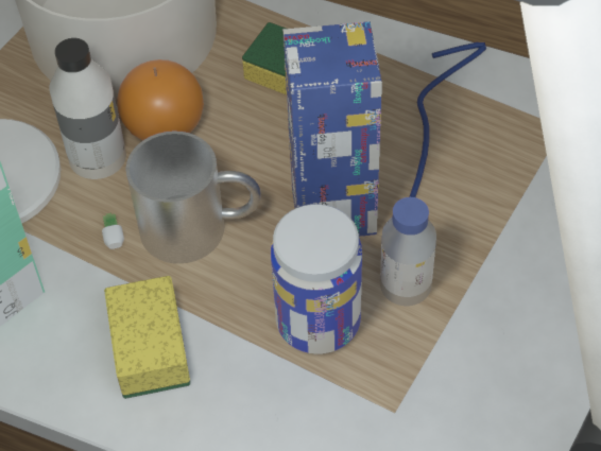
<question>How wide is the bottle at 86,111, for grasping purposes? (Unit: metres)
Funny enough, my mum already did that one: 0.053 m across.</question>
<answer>0.053 m.</answer>
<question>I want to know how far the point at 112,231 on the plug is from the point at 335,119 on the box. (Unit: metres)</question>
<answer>Around 0.258 m.</answer>
